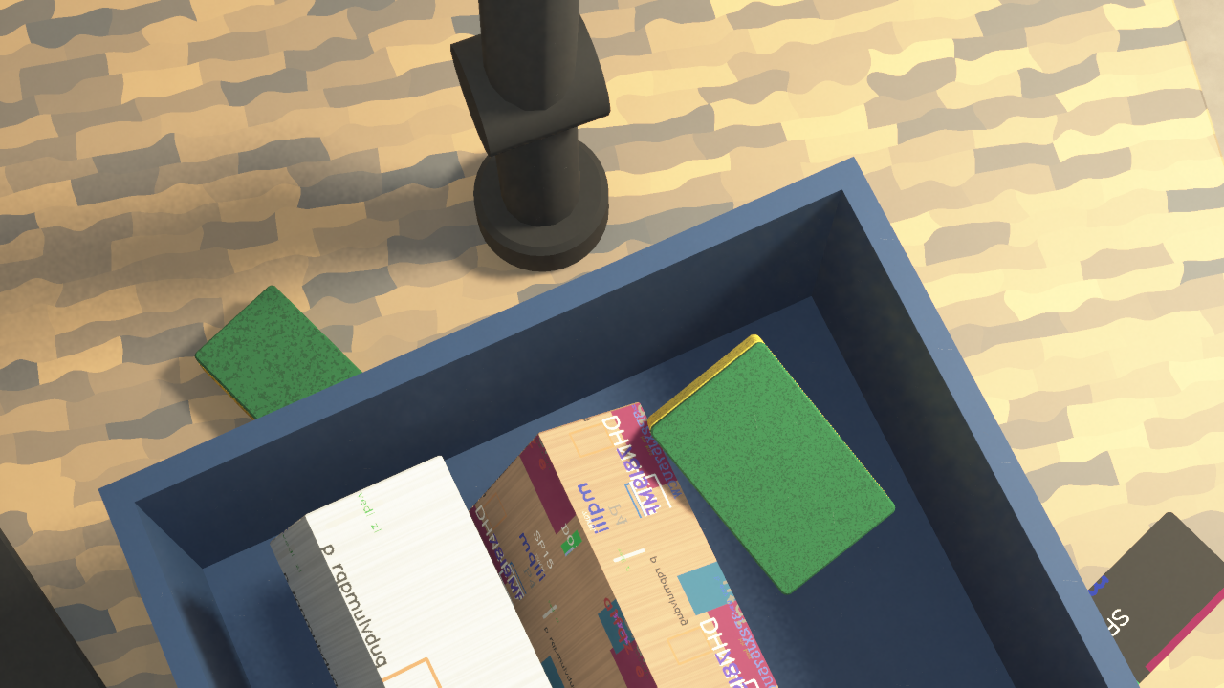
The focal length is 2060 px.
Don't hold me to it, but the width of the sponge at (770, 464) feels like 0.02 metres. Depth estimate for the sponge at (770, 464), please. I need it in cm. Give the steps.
True size ~ 6.9 cm
Endpoints: (713, 511), (826, 420)
Apparent size = sqrt((826 - 713)**2 + (511 - 420)**2) = 145 px
Distance from the camera = focal length * true size / apparent size = 2060 * 6.9 / 145 = 98.0 cm
